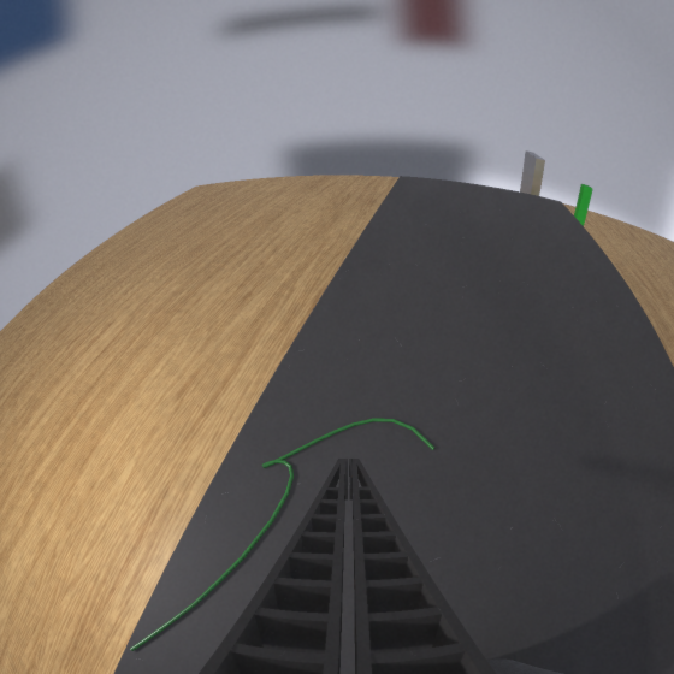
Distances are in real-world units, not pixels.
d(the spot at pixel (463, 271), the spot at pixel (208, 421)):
1195 mm.
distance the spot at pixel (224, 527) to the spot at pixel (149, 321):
2024 mm.
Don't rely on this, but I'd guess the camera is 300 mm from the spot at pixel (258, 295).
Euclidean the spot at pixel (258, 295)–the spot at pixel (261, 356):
559 mm.
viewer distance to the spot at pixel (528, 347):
301 mm.
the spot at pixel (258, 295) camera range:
1909 mm.
